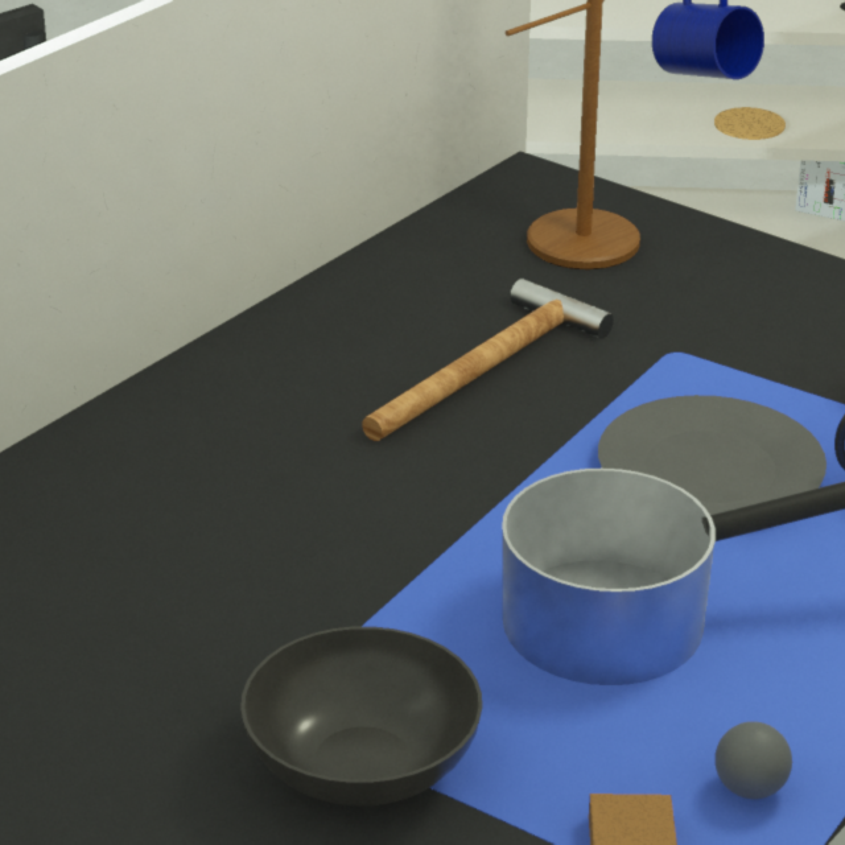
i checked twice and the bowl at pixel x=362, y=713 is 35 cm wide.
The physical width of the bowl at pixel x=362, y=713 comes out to 35 cm.
